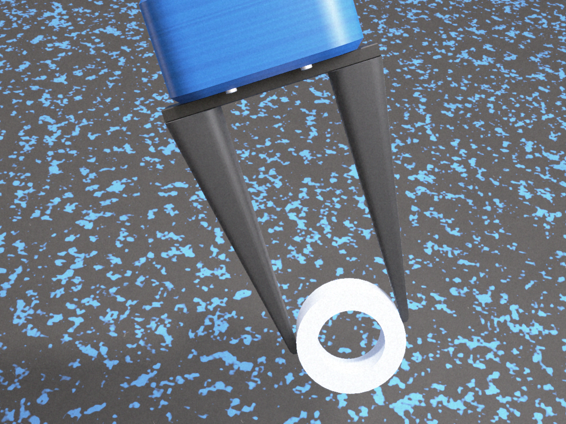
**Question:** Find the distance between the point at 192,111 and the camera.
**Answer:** 367mm.

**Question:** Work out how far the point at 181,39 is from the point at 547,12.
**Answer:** 998mm.

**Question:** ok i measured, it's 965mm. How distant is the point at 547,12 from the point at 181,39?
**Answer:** 965mm.

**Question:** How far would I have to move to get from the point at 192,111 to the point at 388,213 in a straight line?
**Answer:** 96mm.

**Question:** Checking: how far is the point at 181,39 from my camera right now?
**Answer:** 338mm.

